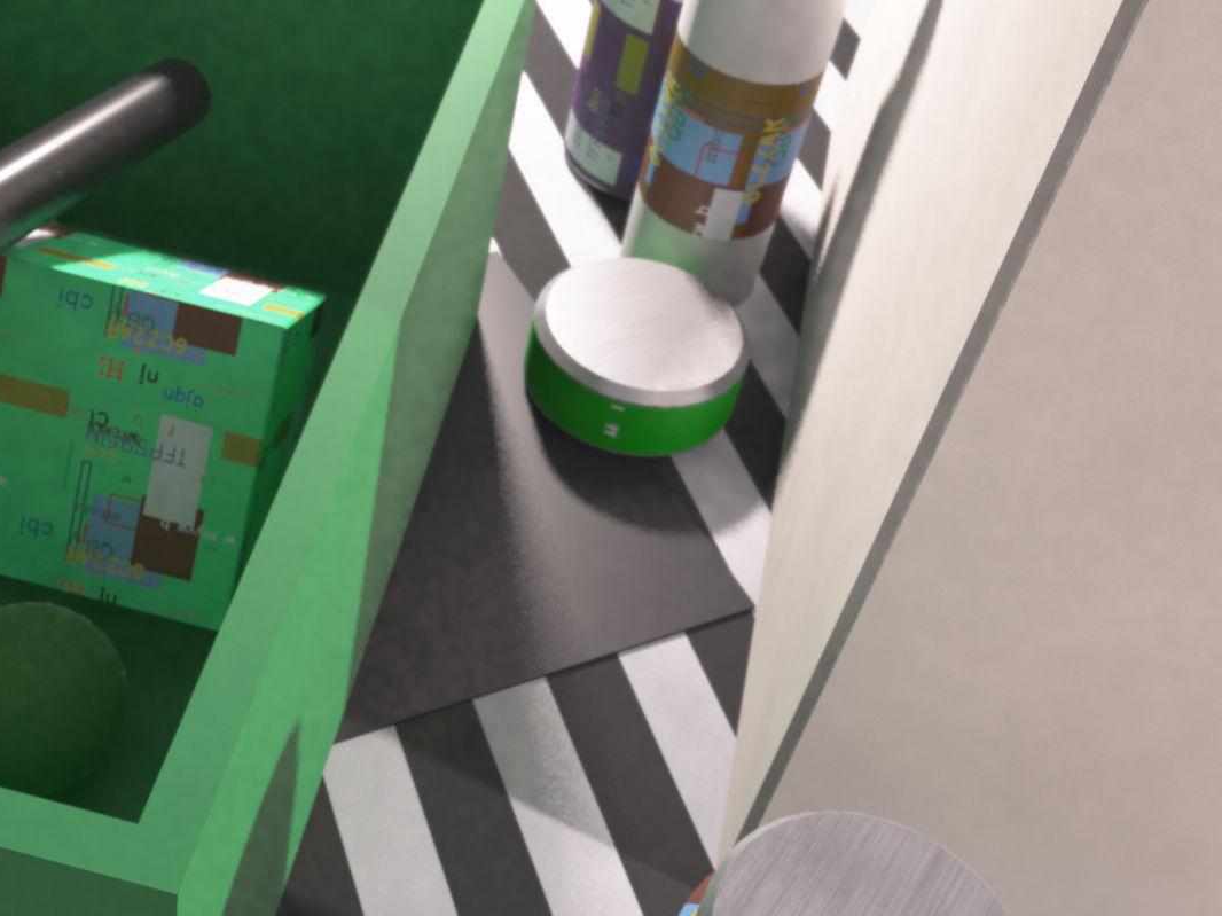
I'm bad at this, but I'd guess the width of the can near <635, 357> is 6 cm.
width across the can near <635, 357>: 8 cm
